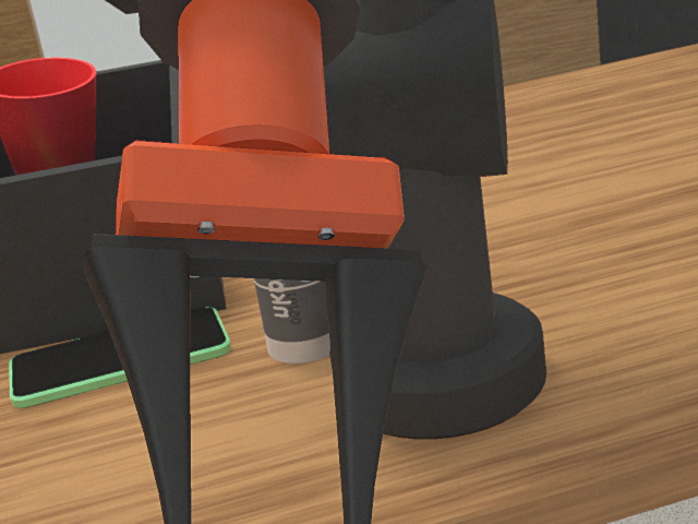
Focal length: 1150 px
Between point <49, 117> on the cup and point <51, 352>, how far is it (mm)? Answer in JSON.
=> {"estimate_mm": 224}
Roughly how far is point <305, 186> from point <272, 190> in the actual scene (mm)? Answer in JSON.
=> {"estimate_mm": 10}
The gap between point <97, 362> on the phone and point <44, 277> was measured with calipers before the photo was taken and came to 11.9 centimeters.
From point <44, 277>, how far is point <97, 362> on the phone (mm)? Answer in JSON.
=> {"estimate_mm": 119}
